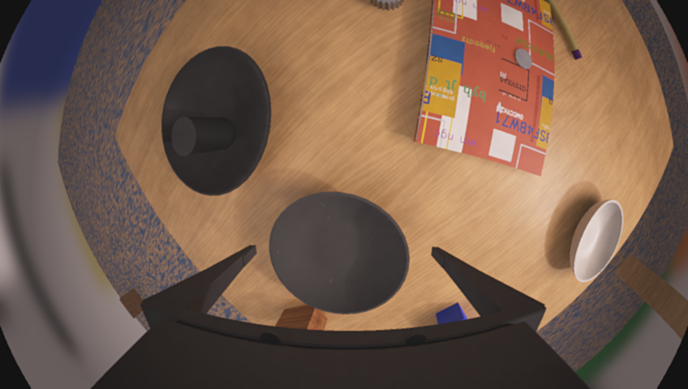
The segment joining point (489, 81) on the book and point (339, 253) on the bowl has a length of 0.25 m.
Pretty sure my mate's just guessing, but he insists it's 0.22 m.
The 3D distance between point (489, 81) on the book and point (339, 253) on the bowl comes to 0.25 m.
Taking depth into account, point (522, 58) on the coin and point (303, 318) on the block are 0.41 m apart.
